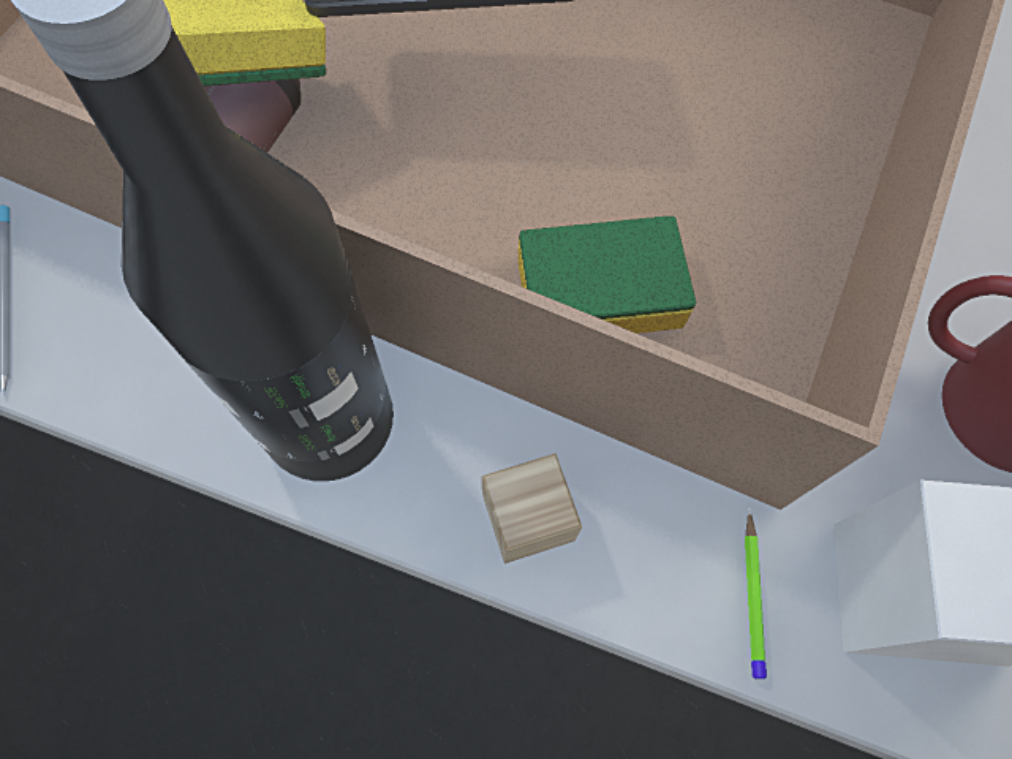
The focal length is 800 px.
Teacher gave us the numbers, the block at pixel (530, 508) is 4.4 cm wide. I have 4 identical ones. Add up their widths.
17.6 cm

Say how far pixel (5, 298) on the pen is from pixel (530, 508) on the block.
35.4 cm

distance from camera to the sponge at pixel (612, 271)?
47.8 cm

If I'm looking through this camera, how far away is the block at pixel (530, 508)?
41.7 cm

